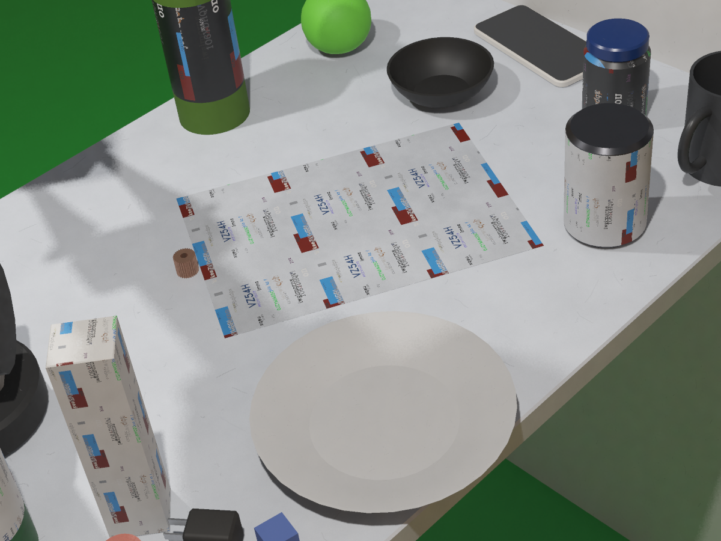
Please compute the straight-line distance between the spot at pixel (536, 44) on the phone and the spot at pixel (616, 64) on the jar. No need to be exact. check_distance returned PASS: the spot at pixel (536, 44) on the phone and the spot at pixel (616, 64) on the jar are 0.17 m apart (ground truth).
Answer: 0.17 m
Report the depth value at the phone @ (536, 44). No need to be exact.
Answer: Around 1.24 m
